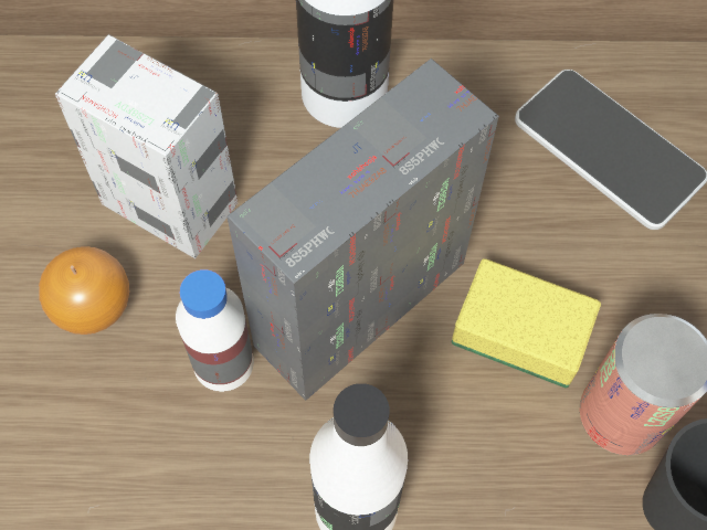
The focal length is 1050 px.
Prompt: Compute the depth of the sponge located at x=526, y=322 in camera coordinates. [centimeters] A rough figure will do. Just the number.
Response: 79

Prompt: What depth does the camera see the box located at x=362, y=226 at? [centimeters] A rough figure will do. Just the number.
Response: 63

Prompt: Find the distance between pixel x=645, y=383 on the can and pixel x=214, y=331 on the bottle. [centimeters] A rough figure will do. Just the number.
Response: 29

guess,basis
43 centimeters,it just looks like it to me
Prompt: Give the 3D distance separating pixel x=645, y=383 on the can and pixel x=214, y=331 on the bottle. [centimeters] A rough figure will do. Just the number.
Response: 29

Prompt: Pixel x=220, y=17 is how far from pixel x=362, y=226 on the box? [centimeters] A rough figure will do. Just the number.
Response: 140

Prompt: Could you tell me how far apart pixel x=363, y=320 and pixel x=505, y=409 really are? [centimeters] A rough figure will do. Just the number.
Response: 13

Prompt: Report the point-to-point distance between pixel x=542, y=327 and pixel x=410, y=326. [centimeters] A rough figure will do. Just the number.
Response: 11

